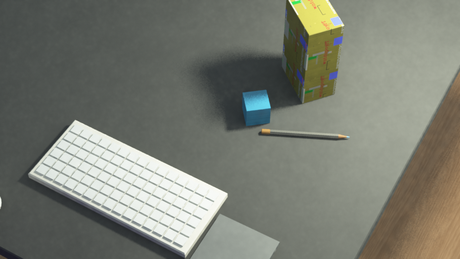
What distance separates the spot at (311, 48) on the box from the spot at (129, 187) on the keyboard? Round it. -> It comes to 37 cm.
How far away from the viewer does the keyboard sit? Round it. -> Roughly 147 cm from the viewpoint.
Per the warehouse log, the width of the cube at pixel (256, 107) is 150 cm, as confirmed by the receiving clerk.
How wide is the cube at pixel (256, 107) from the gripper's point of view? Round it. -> That 150 cm doesn't fit this picture. I'd estimate 5 cm.
